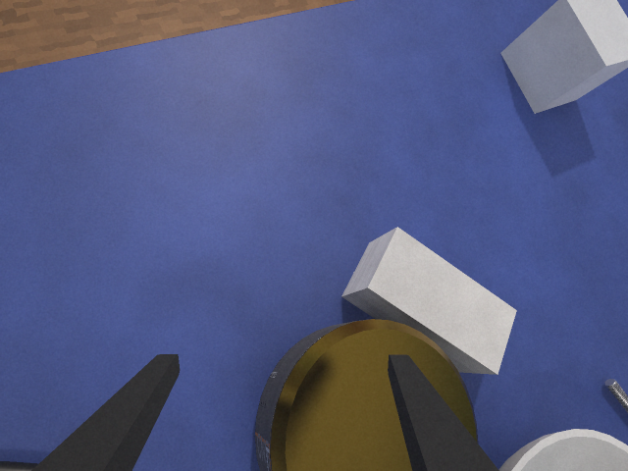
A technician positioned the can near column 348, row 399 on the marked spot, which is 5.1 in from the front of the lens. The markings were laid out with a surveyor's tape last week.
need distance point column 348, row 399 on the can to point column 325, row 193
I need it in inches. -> 3.6
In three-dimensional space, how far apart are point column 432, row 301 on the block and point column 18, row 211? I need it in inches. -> 6.2
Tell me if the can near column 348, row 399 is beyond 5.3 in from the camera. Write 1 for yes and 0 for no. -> 0
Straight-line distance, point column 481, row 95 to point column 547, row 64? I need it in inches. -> 1.6
